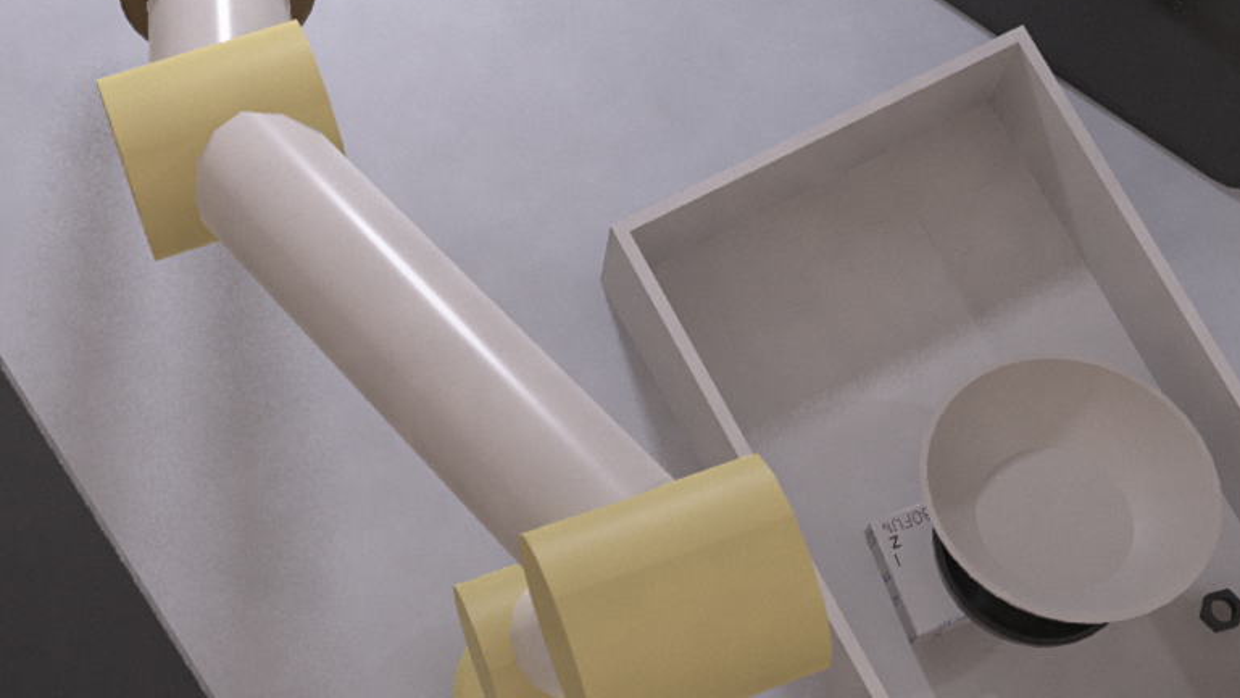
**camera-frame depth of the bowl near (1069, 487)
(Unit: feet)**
Approx. 4 feet.

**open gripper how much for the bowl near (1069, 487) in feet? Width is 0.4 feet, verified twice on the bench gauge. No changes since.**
0.4 feet.

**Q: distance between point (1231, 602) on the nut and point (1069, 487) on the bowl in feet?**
Approx. 0.3 feet.

